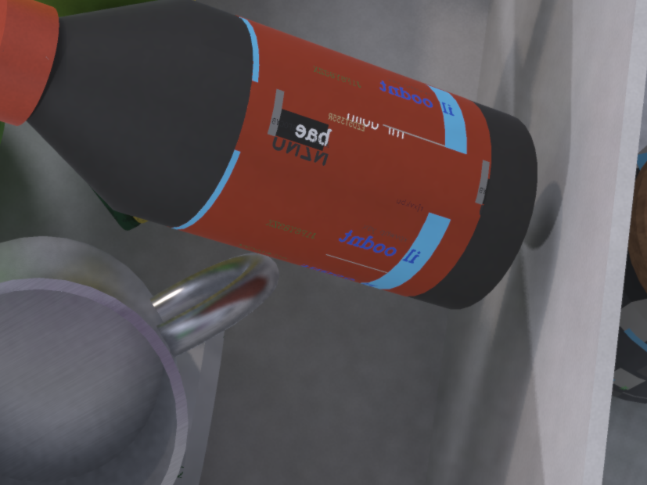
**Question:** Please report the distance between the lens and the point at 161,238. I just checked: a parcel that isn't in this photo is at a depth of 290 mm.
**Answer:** 613 mm

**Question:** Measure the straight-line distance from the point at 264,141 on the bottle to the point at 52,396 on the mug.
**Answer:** 148 mm

